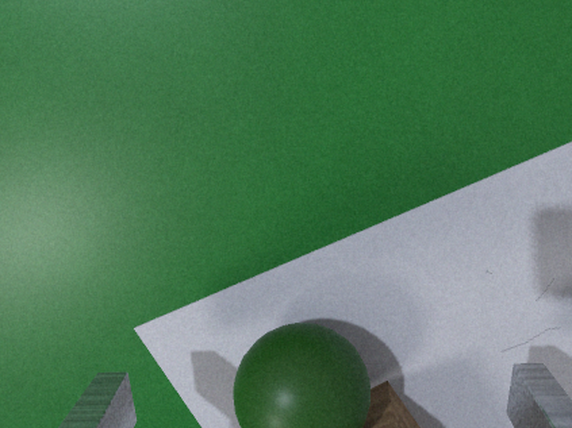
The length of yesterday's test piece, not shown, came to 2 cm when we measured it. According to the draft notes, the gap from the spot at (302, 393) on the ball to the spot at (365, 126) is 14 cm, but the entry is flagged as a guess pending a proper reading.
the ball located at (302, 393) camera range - 14 cm.
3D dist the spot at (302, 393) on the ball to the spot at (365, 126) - 8 cm.
